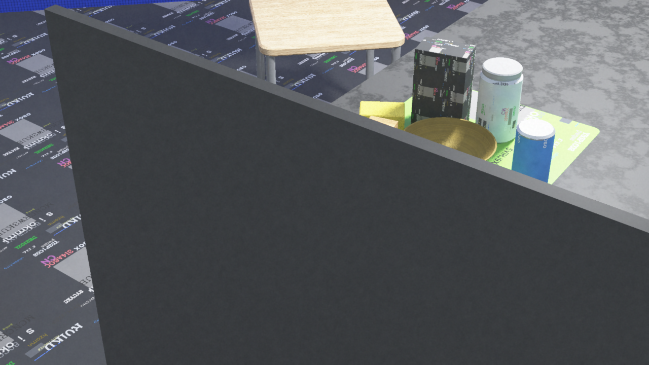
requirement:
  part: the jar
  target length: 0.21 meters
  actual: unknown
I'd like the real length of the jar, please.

around 0.15 meters

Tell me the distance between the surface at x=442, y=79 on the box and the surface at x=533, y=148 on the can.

around 0.27 meters

